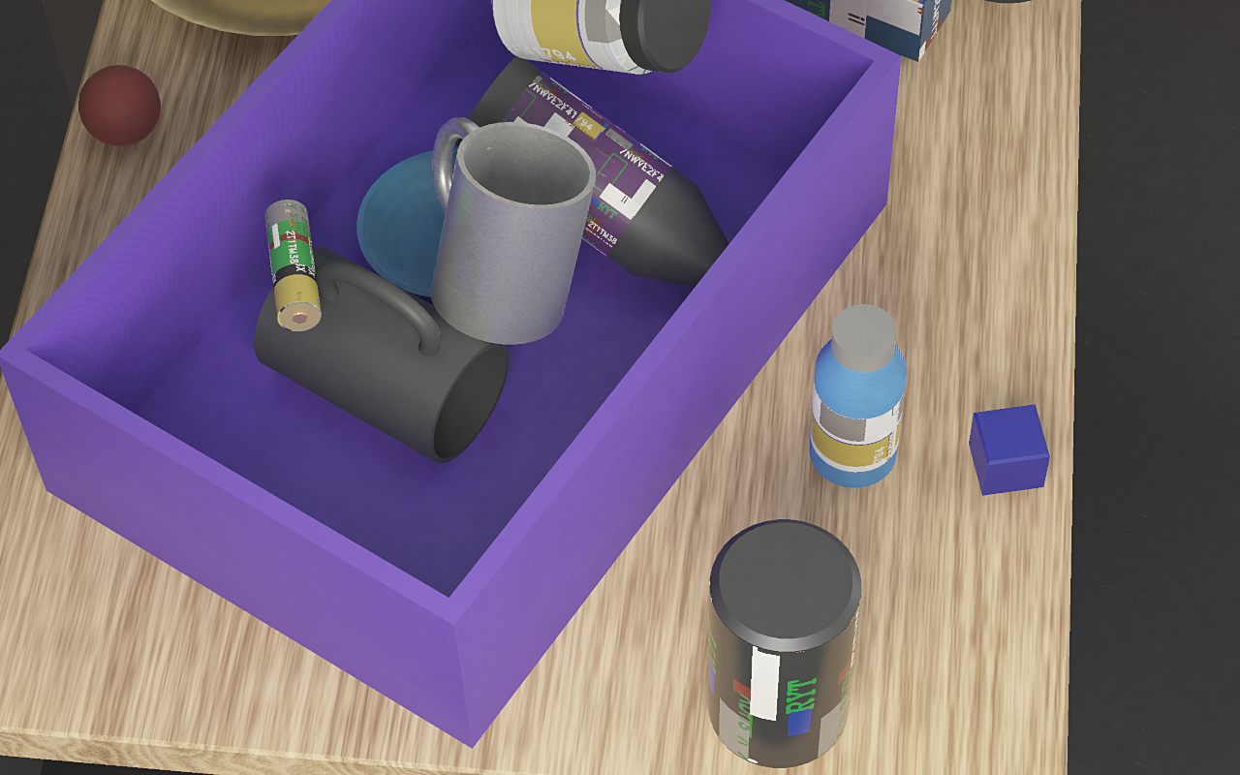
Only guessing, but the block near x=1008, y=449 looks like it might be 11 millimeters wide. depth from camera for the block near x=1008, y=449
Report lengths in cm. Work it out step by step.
True size ≈ 3.7 cm
Endpoints: (972, 454), (1046, 444)
Size in pixels = √((1046 − 972)² + (454 − 444)²) = 75 px
Focal length ≈ 2740 px
Distance from the camera = focal length × true size / size in pixels = 2740 × 3.7 / 75 = 135.2 cm
